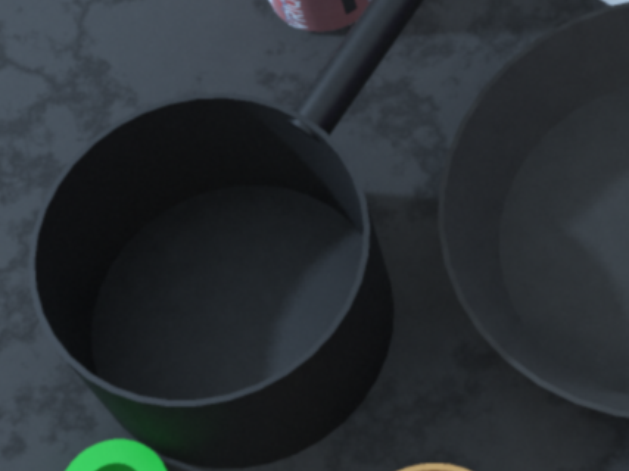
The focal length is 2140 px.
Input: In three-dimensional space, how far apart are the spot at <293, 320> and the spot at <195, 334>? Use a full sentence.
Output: The distance from the spot at <293, 320> to the spot at <195, 334> is 5.3 cm.
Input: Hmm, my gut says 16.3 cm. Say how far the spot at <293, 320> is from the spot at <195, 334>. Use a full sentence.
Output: In the real scene, the spot at <293, 320> and the spot at <195, 334> are separated by 5.3 cm, point to point.
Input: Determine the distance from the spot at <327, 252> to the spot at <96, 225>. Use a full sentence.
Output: The straight-line distance between the spot at <327, 252> and the spot at <96, 225> is 12.2 cm.
